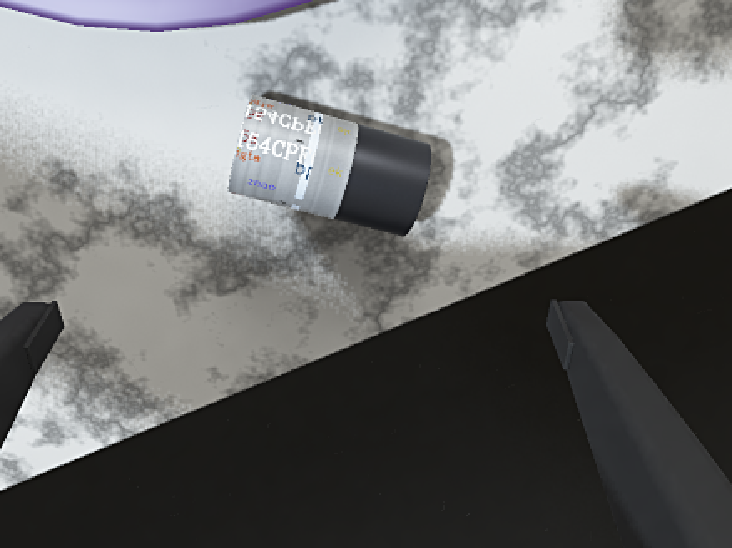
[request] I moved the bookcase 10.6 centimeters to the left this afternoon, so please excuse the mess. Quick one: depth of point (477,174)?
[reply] 25 centimeters.
